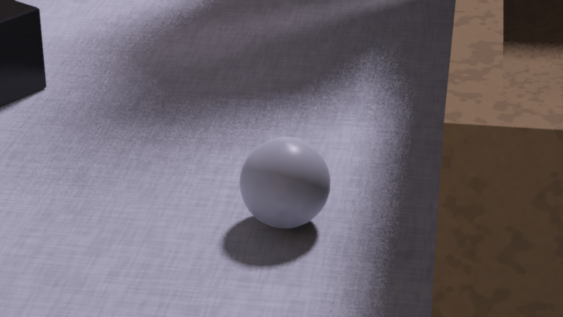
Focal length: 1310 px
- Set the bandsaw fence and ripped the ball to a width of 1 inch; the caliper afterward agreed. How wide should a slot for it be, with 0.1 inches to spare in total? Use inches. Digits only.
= 1.1
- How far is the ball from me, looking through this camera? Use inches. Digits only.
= 14.2
